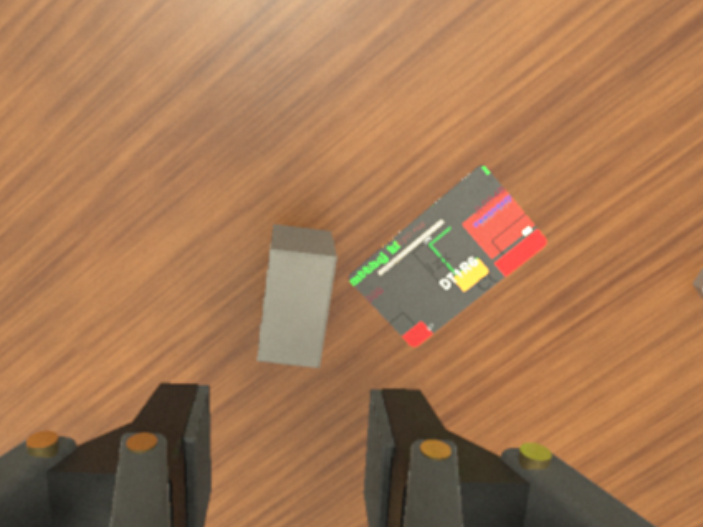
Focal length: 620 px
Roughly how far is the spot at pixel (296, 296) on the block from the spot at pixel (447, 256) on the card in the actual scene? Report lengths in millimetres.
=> about 86 mm
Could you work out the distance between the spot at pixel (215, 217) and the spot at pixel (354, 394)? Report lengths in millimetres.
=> about 121 mm
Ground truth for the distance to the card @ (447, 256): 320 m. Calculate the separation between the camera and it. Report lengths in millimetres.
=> About 316 mm, going by the photo. Is 320 m a typo?
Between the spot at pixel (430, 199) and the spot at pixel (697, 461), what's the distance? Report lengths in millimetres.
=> about 219 mm
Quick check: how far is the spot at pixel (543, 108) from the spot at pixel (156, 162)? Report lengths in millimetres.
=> about 183 mm
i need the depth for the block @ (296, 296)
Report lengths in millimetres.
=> about 270 mm
